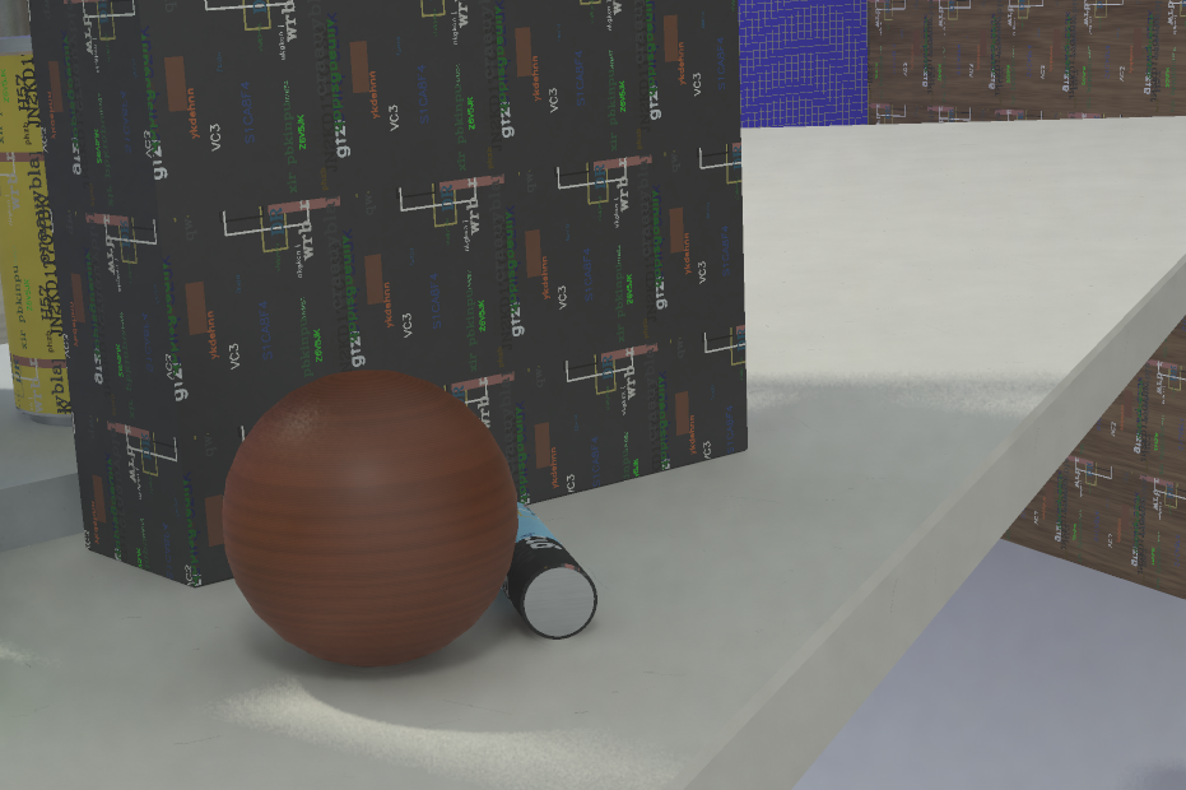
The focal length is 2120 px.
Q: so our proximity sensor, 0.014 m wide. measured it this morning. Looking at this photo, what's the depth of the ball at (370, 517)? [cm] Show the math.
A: True span ≈ 6.4 cm
Edge pixels: (223, 530), (516, 506)
Span in the image = sqrt((516 - 223)^2 + (530 - 506)^2) = 294 px
Depth = focal length * true span / span in the image = 2120 * 6.4 / 294 = 46.1 cm
